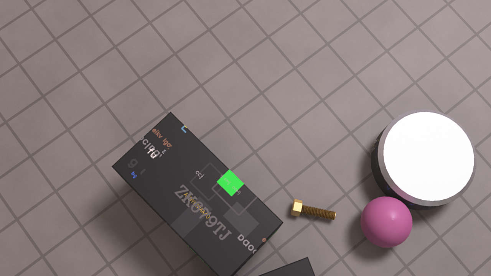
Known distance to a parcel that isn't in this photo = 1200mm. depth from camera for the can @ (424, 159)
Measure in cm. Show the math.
True size ≈ 8.7 cm
Edge pixels: (388, 196), (460, 124)
Apparent size = sqrt((460 - 388)^2 + (196 - 124)^2) = 102 px
Focal length ≈ 600 px
Depth = focal length * true size / apparent size = 600 * 8.7 / 102 = 51.2 cm
